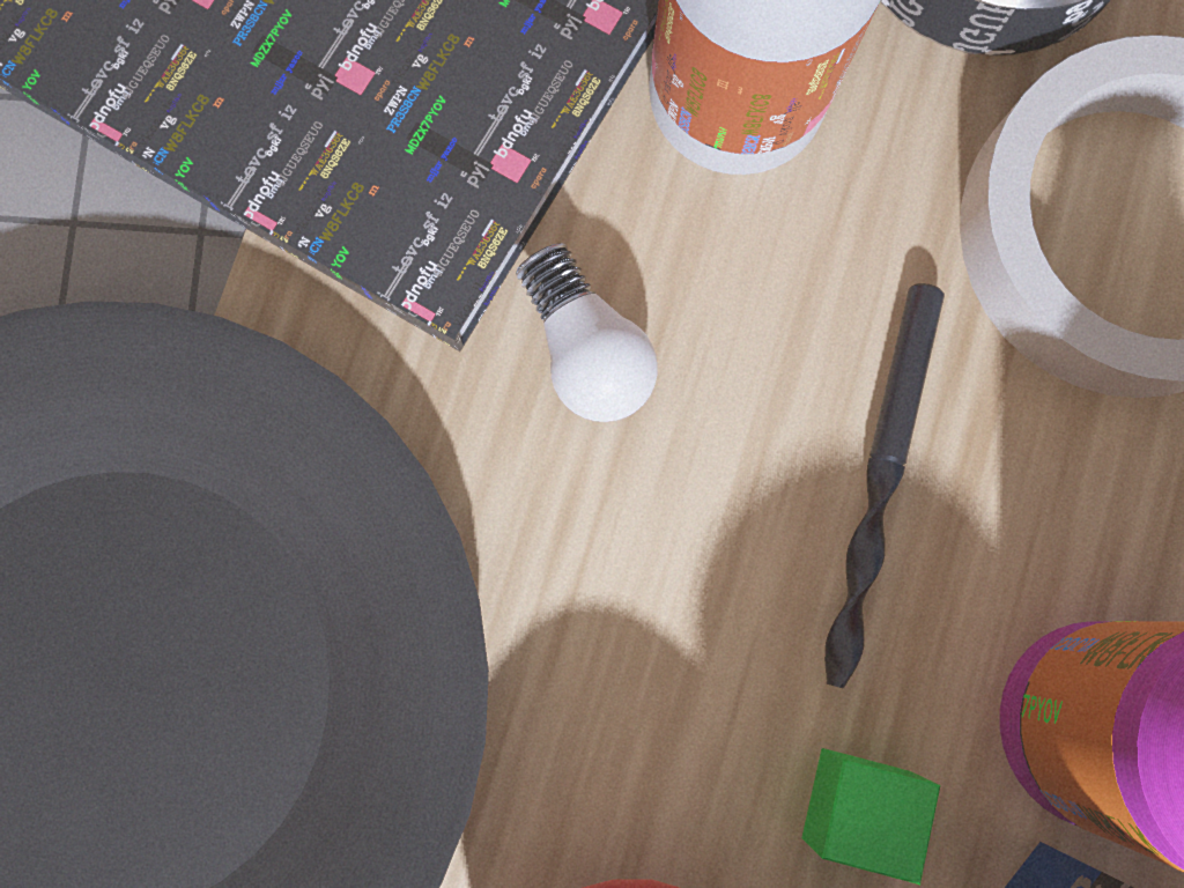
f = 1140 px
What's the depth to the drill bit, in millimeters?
It's about 318 millimetres away.
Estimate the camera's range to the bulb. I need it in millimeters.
It's 302 millimetres away.
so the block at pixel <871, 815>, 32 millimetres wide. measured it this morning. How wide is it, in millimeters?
32 millimetres
